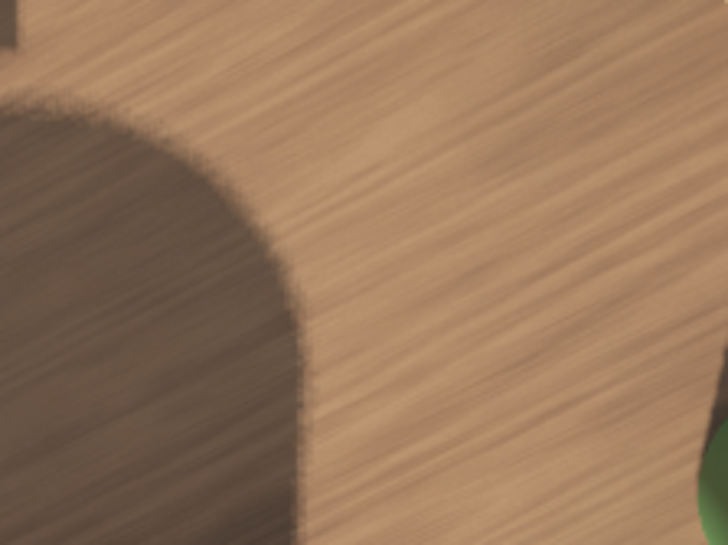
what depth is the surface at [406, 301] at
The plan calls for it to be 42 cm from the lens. The surface at [406, 301] sits 20.8 cm from the camera.
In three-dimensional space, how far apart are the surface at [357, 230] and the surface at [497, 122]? Going straight from the surface at [357, 230] to the surface at [497, 122] covers 2.7 cm.
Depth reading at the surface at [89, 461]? The range from the camera to the surface at [89, 461] is 21.3 cm.
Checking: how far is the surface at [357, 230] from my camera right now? The scene depth at the surface at [357, 230] is 20.5 cm.
